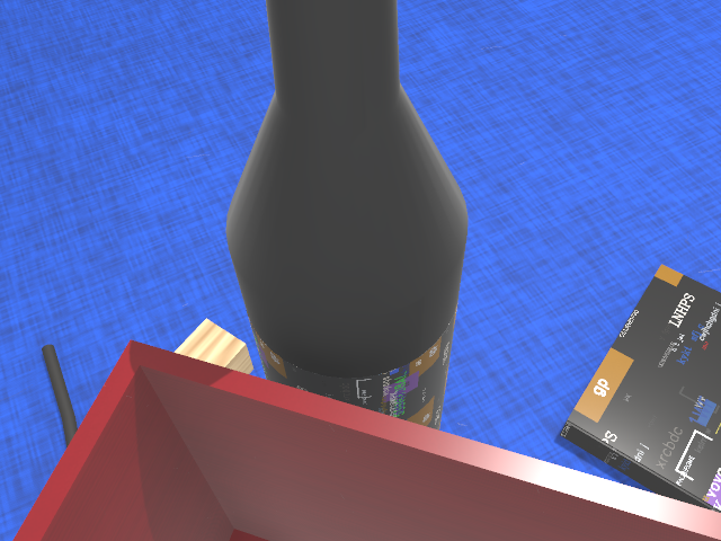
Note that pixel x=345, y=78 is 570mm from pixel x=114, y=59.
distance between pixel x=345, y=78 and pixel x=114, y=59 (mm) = 570
